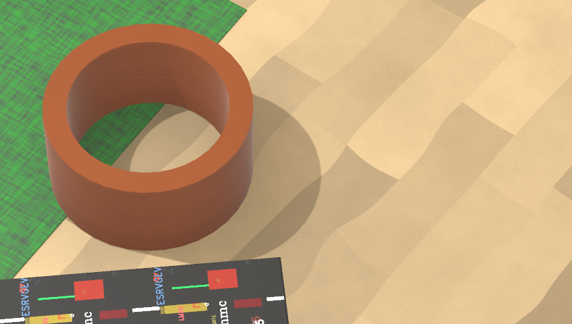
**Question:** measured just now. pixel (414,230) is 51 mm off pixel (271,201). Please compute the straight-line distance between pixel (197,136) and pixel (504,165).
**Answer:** About 109 mm

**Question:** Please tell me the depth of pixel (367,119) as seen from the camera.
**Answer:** About 811 mm

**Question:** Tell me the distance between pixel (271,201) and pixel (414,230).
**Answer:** 51 mm

